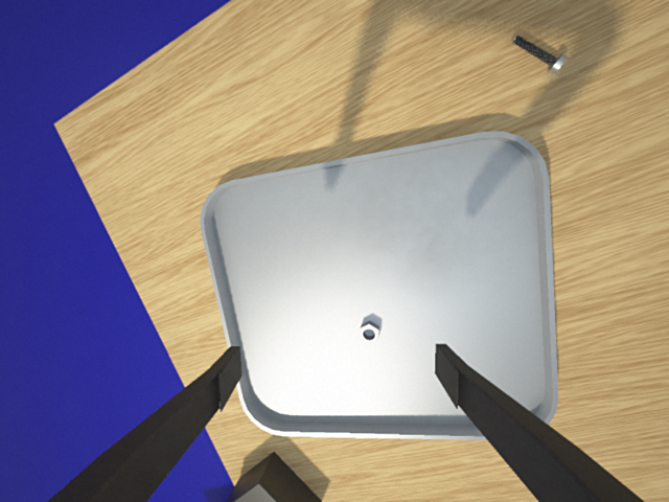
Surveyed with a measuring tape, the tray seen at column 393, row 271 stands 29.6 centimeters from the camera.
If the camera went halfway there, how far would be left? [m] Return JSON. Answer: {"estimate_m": 0.148}
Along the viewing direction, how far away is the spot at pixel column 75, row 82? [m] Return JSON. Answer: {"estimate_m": 1.143}
